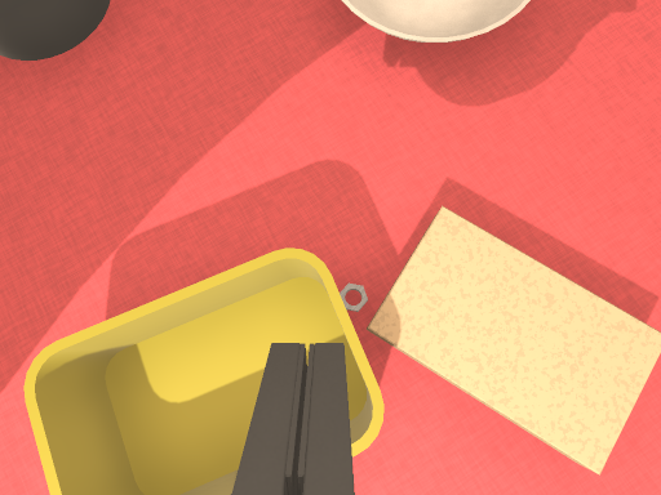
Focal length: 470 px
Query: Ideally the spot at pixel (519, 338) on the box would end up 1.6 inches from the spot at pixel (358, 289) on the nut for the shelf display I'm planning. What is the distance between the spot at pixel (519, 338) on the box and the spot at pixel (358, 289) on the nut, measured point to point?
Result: approx 3.8 inches
